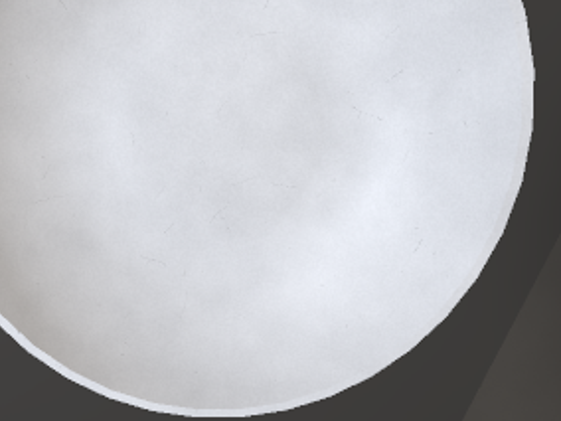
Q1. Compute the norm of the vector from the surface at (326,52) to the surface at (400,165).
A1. 1.6 inches

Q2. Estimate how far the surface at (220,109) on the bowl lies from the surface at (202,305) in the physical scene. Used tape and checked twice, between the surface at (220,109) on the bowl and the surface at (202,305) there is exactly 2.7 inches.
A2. 2.7 inches

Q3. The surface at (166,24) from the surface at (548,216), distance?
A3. 5.9 inches

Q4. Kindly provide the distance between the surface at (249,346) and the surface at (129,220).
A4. 2.5 inches

